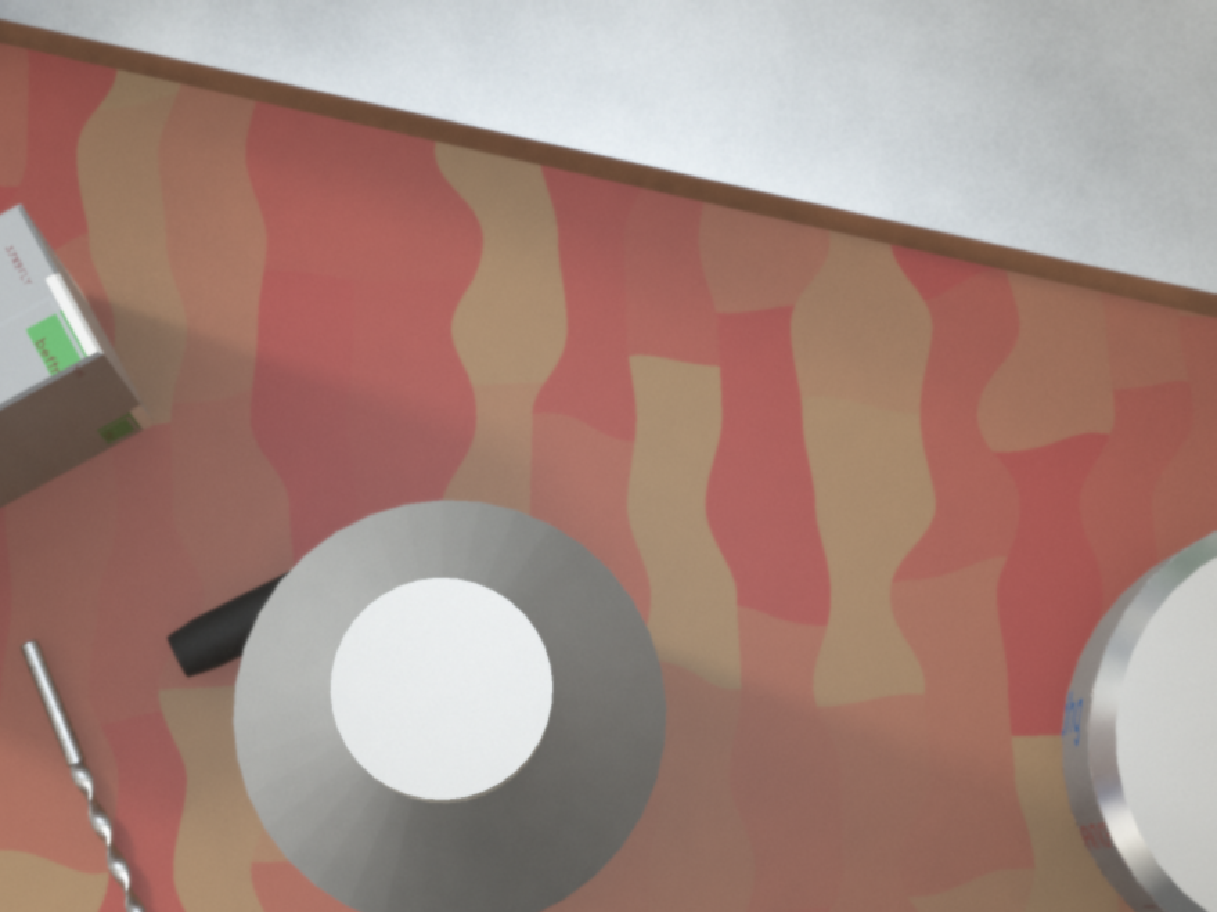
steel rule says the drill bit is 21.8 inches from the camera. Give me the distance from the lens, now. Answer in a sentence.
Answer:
The camera is 21.8 inches from the drill bit.
